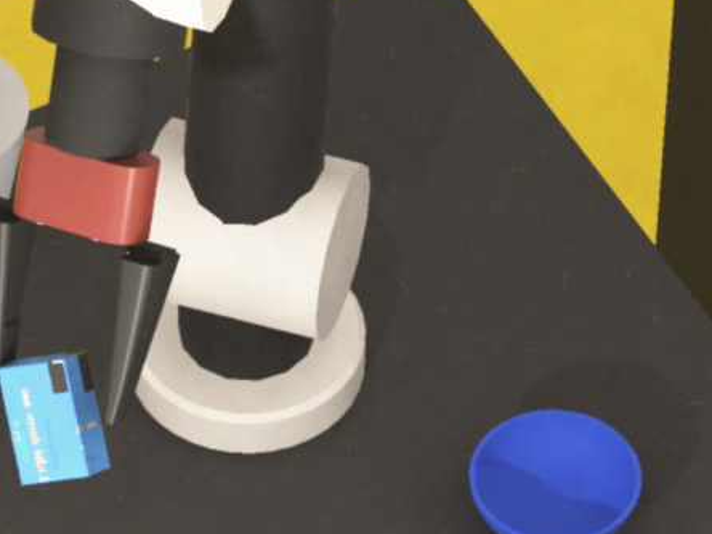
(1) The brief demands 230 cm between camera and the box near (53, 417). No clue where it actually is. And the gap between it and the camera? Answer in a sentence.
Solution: Its depth is about 393 cm.
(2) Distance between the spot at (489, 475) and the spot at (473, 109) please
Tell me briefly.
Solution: Roughly 30 cm.
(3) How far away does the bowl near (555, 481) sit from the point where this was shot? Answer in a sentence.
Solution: It's 436 cm away.
